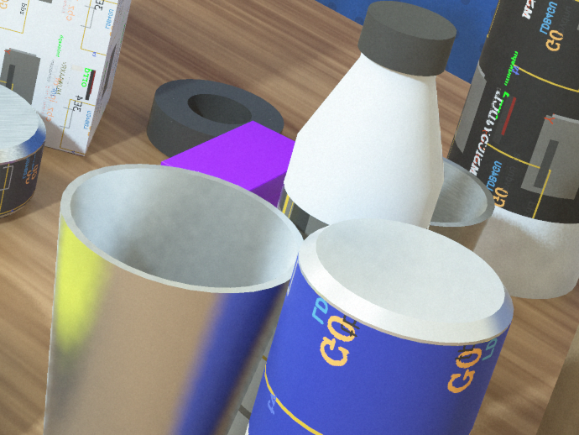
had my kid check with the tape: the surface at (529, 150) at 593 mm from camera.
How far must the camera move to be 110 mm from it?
It works out to 483 mm.
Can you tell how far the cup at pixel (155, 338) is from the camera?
The camera is 412 mm from the cup at pixel (155, 338).
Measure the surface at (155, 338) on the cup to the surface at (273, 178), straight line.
It comes to 160 mm.
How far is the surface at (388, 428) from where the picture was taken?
The camera is 392 mm from the surface at (388, 428).
